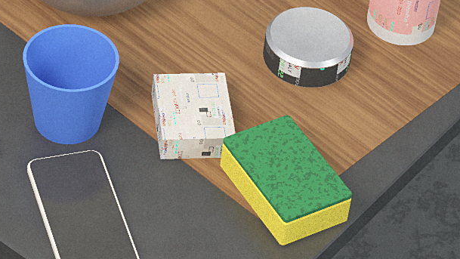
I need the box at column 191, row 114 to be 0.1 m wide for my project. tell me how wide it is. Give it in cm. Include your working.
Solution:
Depth: about 197.1 cm
Endpoints: (154, 116), (231, 114)
Size in the image = sqrt((231 - 154)^2 + (116 - 114)^2) = 77 px
Focal length: about 2120 px
Physical size = depth * size in the image / focal length = 197.1 * 77 / 2120 = 7.2 cm
